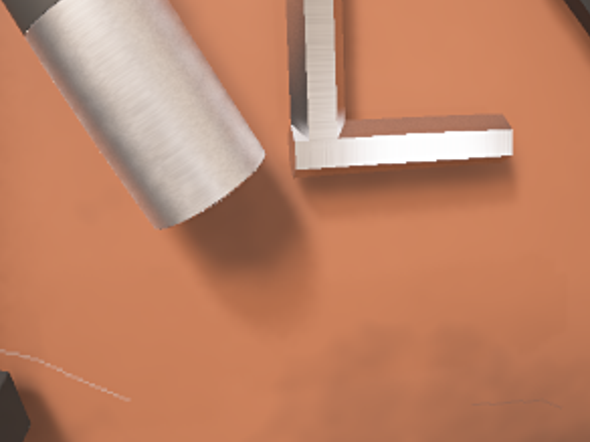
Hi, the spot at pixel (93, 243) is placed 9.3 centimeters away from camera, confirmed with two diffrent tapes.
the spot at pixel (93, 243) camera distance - 9.3 centimeters
